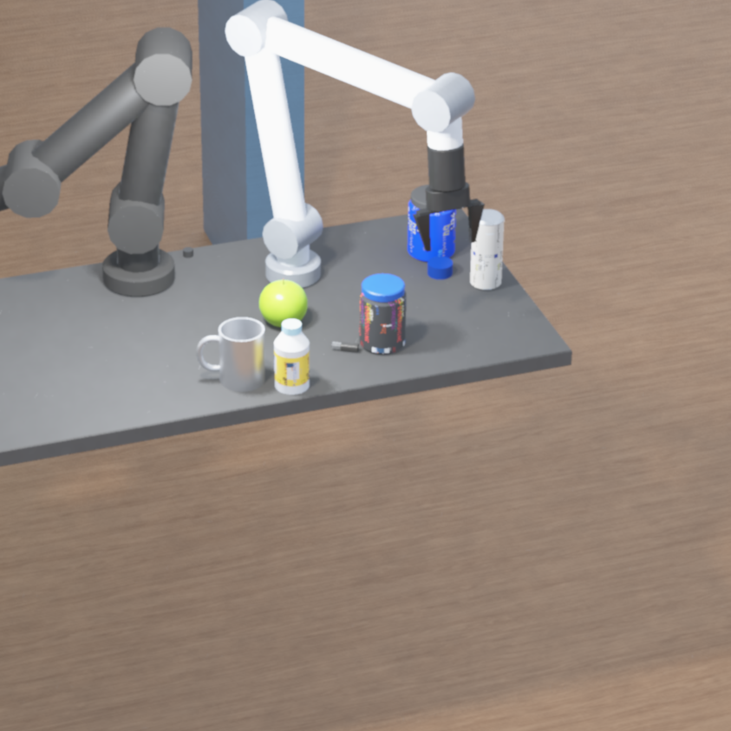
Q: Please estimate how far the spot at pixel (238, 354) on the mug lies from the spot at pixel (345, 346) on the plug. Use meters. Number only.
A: 0.22
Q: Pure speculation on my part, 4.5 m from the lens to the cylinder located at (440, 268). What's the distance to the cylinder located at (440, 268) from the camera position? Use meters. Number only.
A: 4.4
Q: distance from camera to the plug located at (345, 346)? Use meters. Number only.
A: 4.21
